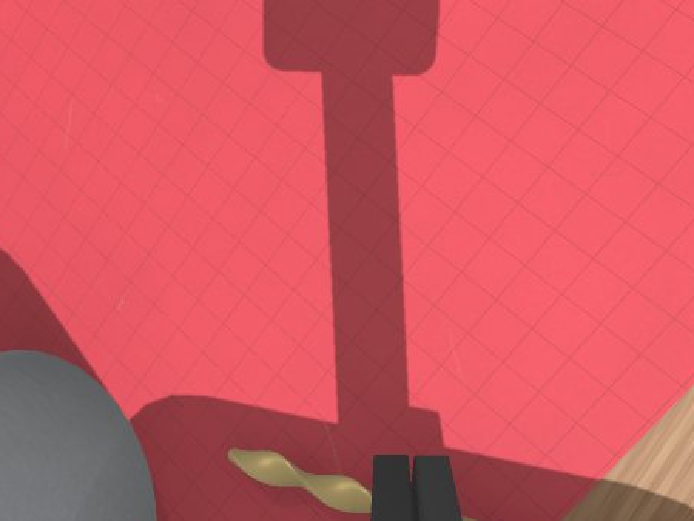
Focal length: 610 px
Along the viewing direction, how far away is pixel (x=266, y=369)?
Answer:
Pixel (x=266, y=369) is at a depth of 0.13 metres.
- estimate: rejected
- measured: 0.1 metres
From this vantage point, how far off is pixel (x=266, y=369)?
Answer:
The distance from the camera to pixel (x=266, y=369) is 0.1 metres.
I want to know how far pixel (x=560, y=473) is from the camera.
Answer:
Relative to the camera, pixel (x=560, y=473) sits at a depth of 0.09 metres.
